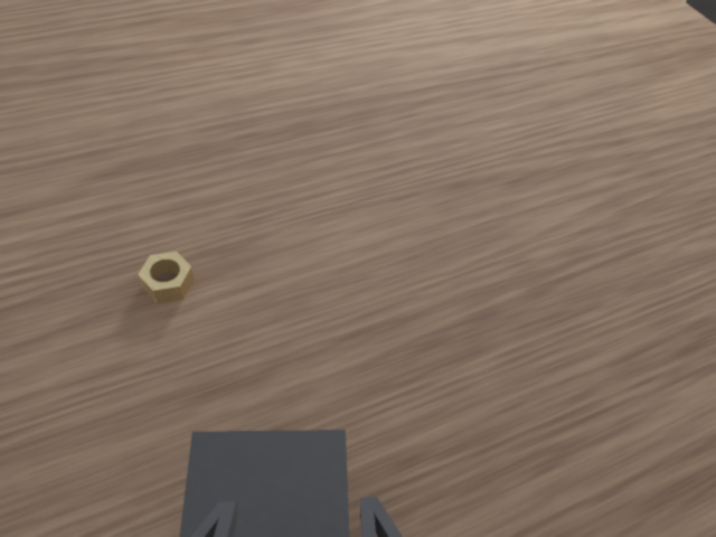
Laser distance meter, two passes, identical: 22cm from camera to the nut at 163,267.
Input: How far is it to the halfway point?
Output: 11cm
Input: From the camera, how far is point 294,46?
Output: 31.4cm
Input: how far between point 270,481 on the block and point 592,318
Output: 13.7cm
